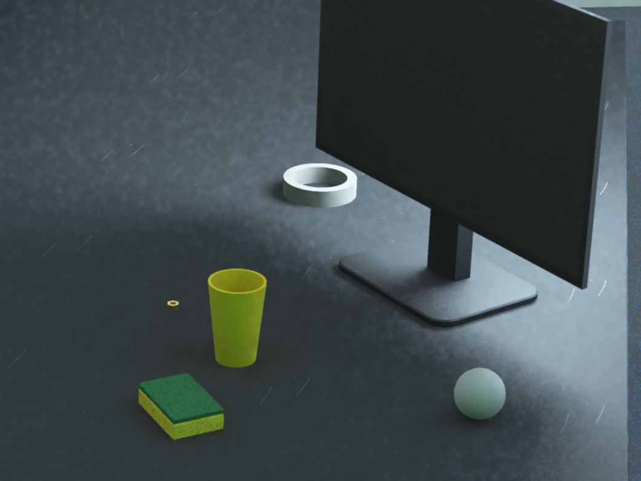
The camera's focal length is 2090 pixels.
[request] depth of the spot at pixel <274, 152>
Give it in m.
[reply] approx. 3.01 m
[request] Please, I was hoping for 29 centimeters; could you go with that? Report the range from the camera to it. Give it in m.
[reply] approx. 3.01 m
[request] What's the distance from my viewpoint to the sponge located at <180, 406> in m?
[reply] approx. 2.25 m
